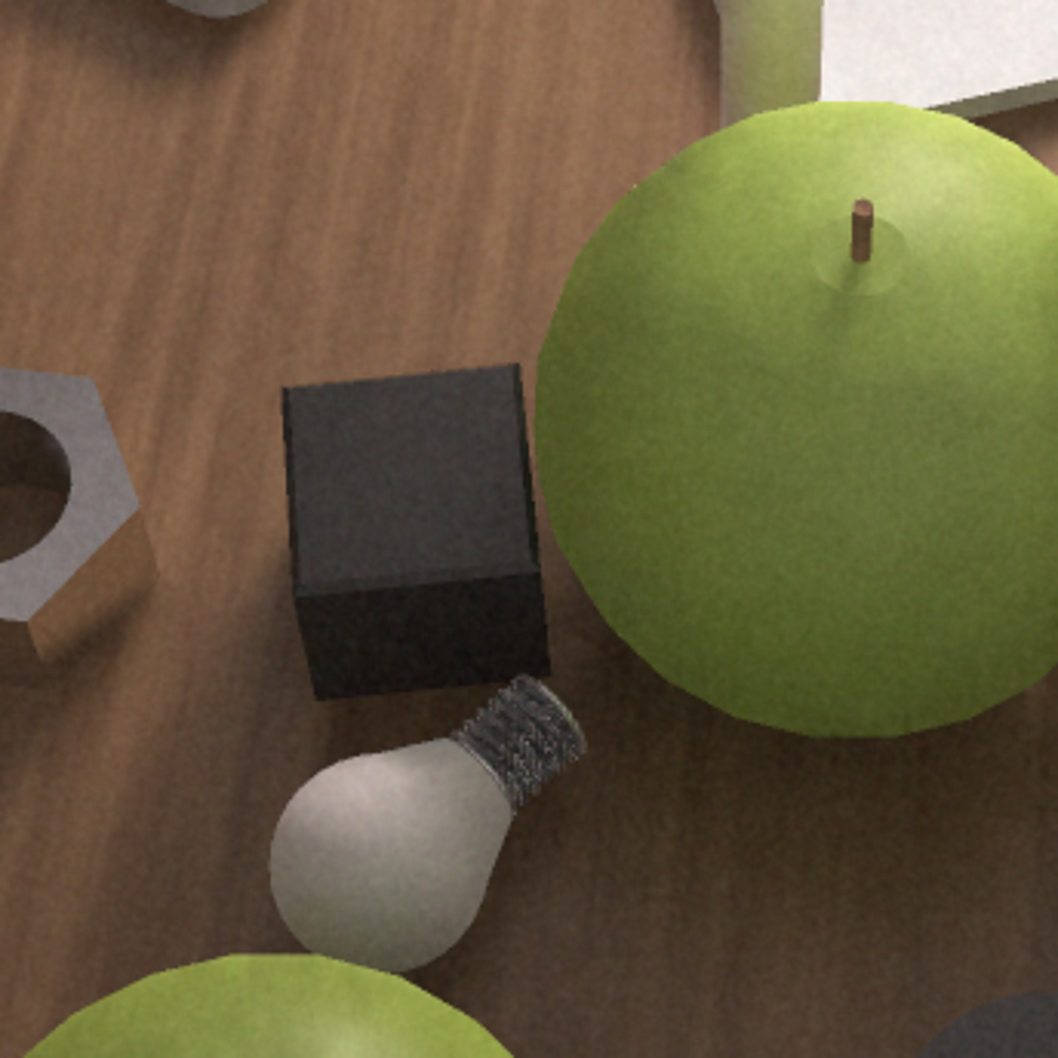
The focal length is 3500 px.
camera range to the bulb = 44.1 centimetres
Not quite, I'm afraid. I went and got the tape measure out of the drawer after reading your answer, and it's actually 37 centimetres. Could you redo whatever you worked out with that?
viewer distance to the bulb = 37 centimetres
